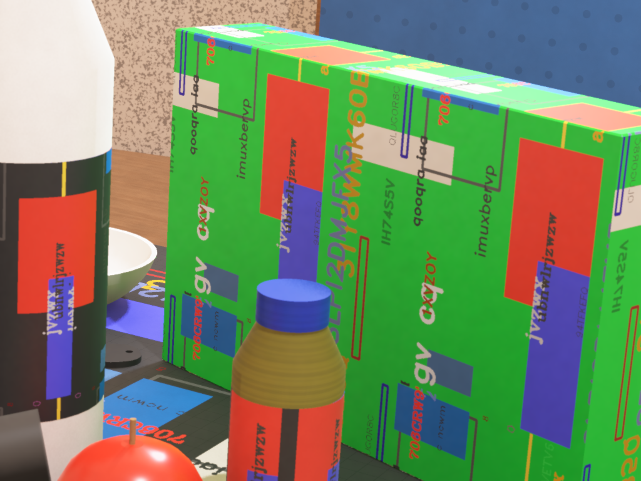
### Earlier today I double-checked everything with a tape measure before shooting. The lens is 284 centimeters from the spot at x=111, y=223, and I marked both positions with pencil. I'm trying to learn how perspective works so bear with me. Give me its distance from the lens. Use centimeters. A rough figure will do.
284 centimeters

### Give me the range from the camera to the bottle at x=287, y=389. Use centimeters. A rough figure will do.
50 centimeters

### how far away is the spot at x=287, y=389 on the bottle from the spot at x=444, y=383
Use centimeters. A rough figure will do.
8 centimeters

